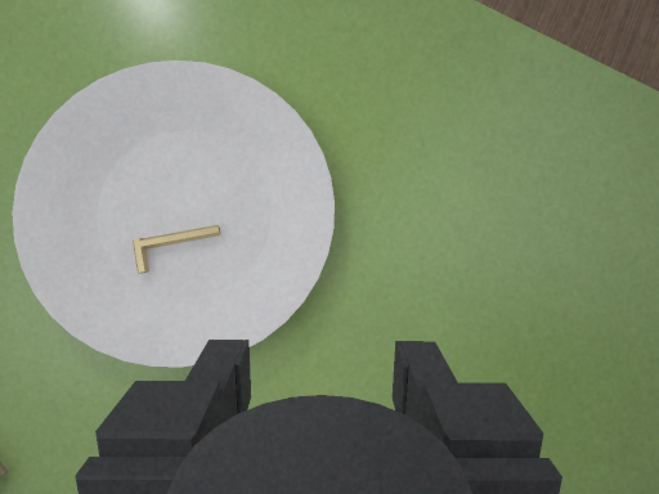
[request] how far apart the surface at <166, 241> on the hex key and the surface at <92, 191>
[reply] 0.08 m
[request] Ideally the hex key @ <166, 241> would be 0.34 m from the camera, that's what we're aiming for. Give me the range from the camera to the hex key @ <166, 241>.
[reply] 0.346 m
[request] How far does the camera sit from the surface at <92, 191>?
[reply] 0.351 m
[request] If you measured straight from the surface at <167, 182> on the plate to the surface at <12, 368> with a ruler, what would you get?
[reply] 0.2 m
